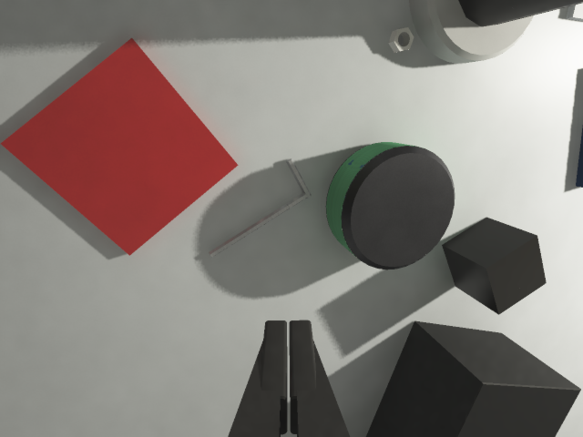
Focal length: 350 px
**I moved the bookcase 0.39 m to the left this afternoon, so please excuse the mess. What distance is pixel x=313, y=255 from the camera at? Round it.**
Relative to the camera, pixel x=313, y=255 sits at a depth of 0.26 m.

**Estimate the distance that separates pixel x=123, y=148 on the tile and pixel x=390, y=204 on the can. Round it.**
Going straight from pixel x=123, y=148 on the tile to pixel x=390, y=204 on the can covers 0.16 m.

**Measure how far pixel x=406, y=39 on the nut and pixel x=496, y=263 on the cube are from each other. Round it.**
The distance from pixel x=406, y=39 on the nut to pixel x=496, y=263 on the cube is 0.17 m.

